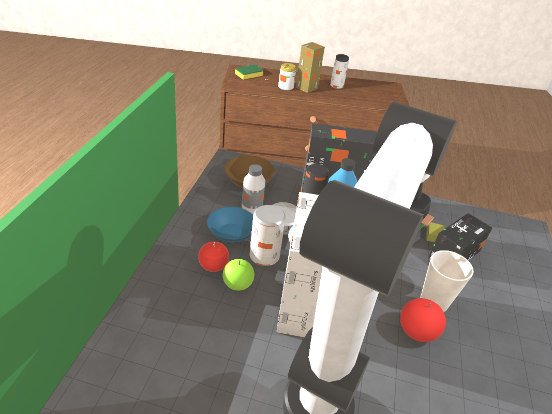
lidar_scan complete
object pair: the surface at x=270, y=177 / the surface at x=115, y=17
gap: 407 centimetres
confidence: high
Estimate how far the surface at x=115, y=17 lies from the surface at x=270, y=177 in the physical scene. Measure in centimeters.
407

